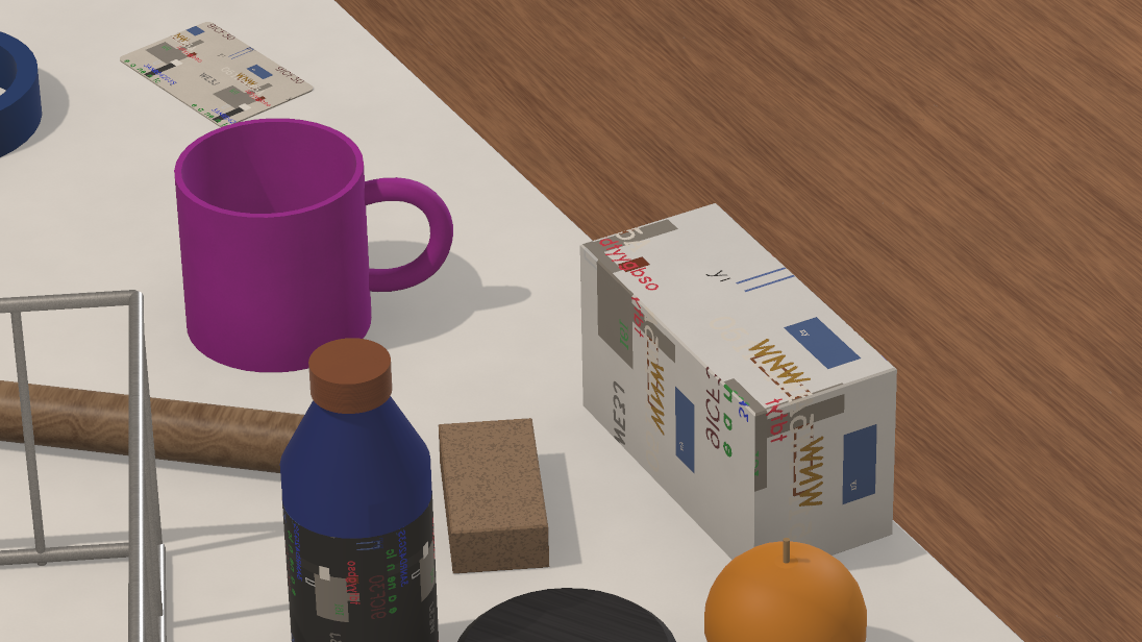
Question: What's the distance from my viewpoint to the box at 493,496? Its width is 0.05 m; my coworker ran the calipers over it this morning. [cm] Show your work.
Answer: Physical size ≈ 5.0 cm (as stated)
Opposite edges: (445, 501), (542, 490)
Size in pixels = sqrt((542 - 445)^2 + (501 - 490)^2) = 98 px
Focal length ≈ 4300 px
Depth = focal length * physical size / size in pixels = 4300 * 5.0 / 98 = 219.4 cm
